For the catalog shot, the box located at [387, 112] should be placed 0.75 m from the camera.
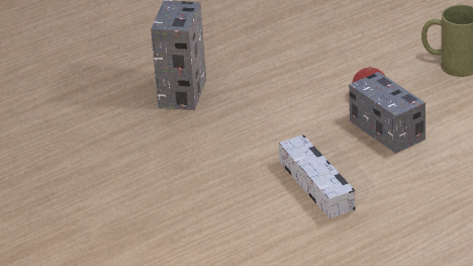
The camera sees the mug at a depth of 3.21 m.
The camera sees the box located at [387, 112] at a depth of 3.03 m.
